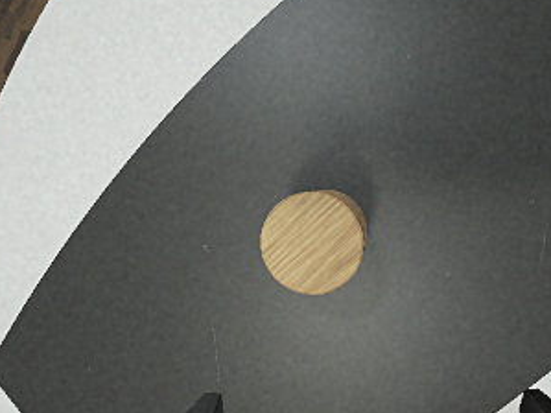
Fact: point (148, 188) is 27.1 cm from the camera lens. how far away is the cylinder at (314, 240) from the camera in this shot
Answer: 19.1 cm
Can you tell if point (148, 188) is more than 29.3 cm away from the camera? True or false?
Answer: false
